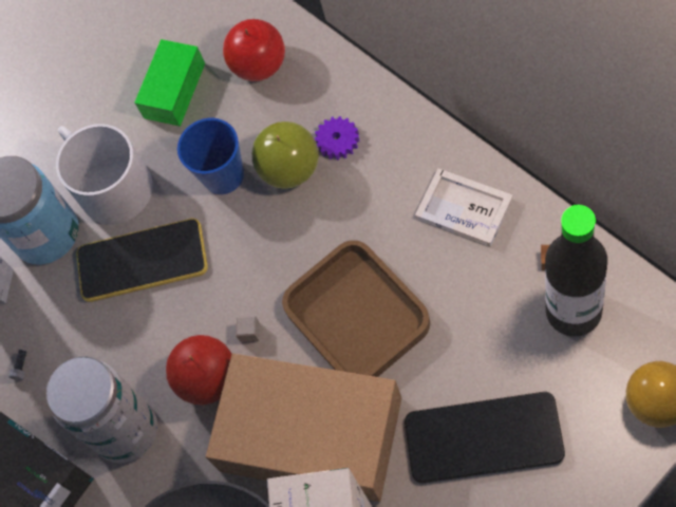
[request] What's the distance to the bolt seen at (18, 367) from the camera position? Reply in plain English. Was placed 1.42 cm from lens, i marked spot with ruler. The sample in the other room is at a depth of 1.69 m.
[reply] I think there's been a mix-up: it looks like 1.42 m, not 1.42 cm.
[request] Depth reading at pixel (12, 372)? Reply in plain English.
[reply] Looks like 1.42 m.
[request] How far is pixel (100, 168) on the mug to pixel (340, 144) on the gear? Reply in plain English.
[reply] approx 0.29 m
